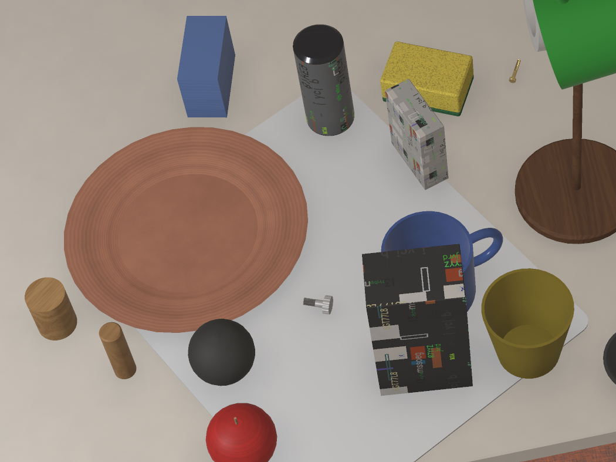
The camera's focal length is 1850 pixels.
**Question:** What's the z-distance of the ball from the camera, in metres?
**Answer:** 1.8 metres

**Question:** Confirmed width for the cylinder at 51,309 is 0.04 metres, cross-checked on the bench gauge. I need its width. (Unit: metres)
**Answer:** 0.04 metres

